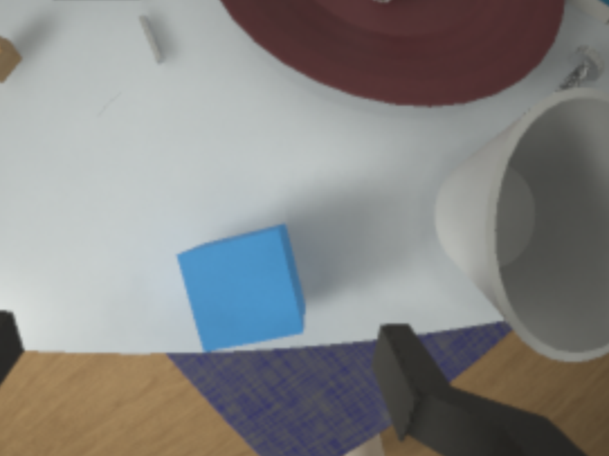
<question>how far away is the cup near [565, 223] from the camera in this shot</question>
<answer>Maybe 162 mm.</answer>
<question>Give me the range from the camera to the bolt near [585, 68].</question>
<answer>Estimated at 170 mm.</answer>
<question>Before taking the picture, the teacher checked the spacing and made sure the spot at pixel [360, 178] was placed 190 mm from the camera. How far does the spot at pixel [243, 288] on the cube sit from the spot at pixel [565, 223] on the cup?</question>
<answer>It comes to 146 mm.</answer>
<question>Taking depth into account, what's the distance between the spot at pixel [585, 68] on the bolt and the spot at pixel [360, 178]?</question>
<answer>140 mm</answer>
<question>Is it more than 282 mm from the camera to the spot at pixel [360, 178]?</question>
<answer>No.</answer>
